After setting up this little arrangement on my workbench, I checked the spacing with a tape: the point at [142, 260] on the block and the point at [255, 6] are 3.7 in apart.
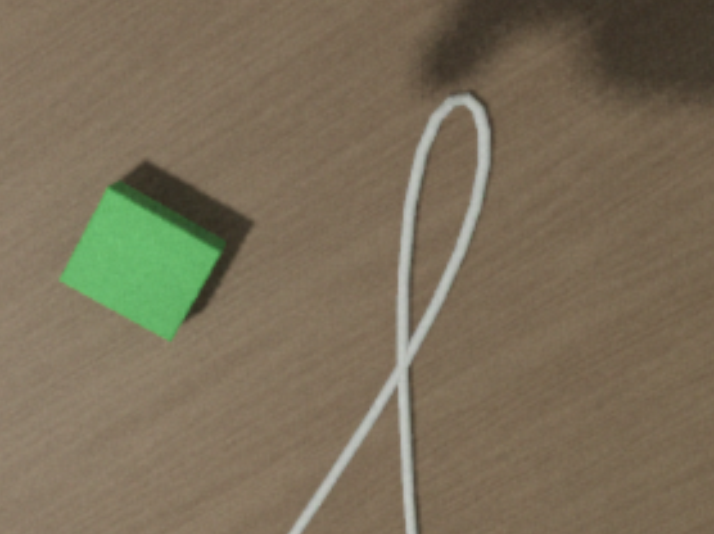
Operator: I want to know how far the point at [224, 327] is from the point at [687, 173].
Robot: Straight line: 6.8 in.
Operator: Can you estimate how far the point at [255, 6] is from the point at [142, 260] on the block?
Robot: 3.7 in, going by the figure you gave.
